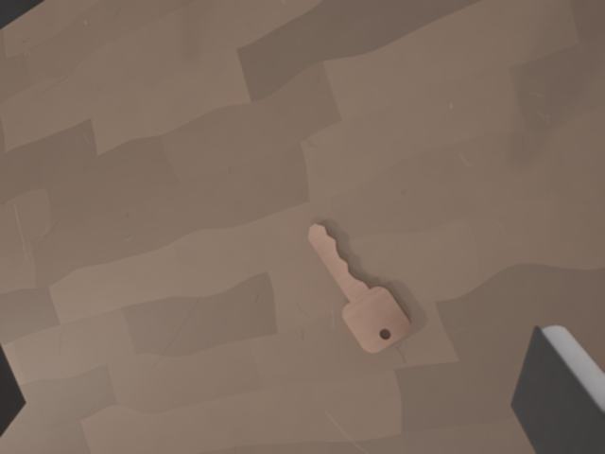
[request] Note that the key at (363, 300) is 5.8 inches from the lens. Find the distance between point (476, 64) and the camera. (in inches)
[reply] 5.3
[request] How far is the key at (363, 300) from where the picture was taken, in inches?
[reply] 5.8
